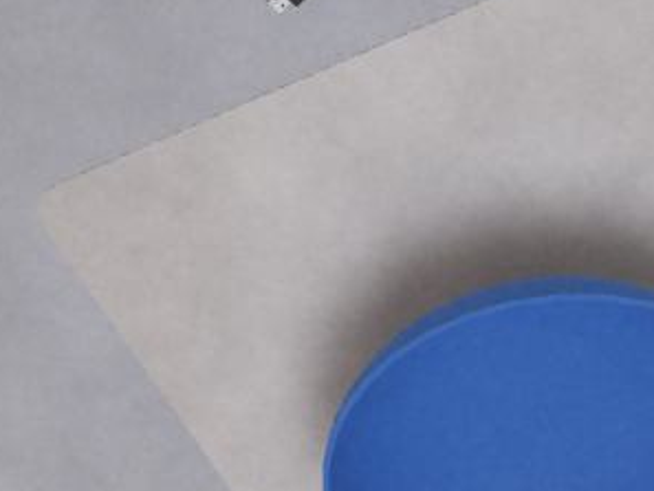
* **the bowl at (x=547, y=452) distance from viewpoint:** 48 centimeters
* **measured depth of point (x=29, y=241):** 42.9 centimeters
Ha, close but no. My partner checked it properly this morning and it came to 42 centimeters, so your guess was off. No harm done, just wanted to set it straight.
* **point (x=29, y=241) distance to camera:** 42 centimeters
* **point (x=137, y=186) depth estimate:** 40.3 centimeters
